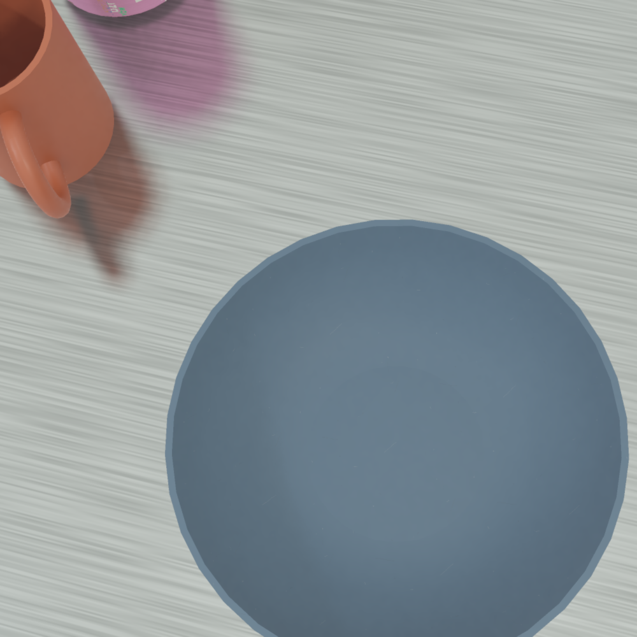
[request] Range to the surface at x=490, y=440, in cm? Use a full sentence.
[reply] The camera sees the surface at x=490, y=440 at a depth of 49.5 centimeters.
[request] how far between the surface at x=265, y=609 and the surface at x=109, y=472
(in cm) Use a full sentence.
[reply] The surface at x=265, y=609 and the surface at x=109, y=472 are 10.8 centimeters apart.
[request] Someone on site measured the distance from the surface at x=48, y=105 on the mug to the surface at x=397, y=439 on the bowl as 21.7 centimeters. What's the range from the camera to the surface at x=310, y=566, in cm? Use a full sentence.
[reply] The range from the camera to the surface at x=310, y=566 is 48 centimeters.
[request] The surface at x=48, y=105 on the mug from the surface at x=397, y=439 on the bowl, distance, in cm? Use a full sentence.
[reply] As the crow flies, the surface at x=48, y=105 on the mug to the surface at x=397, y=439 on the bowl is 21.7 centimeters.
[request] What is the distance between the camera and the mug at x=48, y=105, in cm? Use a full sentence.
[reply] Measured from the camera, the mug at x=48, y=105 is 48.8 centimeters away.
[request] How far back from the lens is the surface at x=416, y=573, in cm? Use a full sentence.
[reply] The range from the camera to the surface at x=416, y=573 is 48 centimeters.
